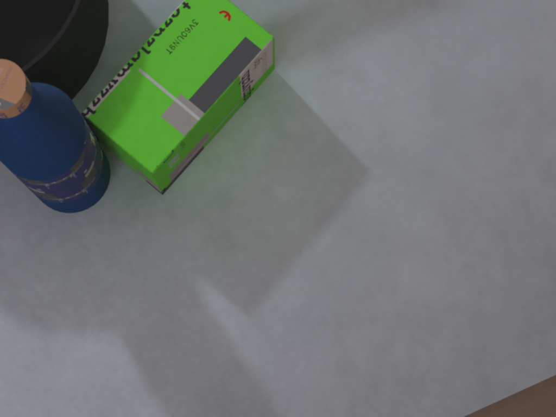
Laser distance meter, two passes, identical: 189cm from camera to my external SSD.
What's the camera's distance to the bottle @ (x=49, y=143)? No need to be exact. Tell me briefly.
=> The camera is 72cm from the bottle @ (x=49, y=143).
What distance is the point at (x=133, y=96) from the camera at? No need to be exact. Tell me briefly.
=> It's roughly 81cm from the lens.
